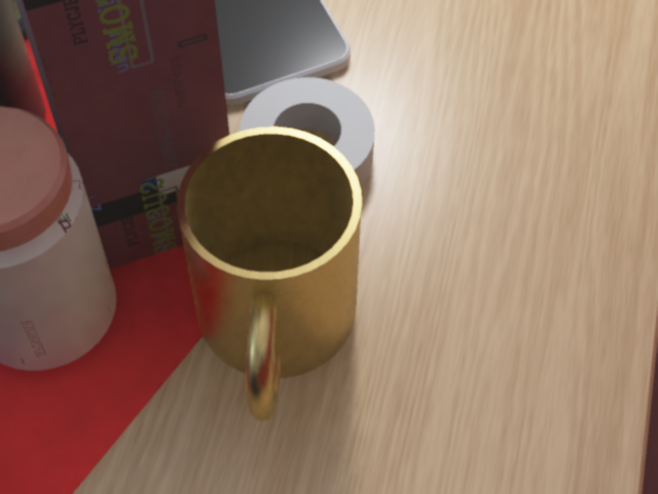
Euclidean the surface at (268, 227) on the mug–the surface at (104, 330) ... 8 cm
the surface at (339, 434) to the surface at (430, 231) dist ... 11 cm
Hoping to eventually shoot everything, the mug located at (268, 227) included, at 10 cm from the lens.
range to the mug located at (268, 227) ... 51 cm
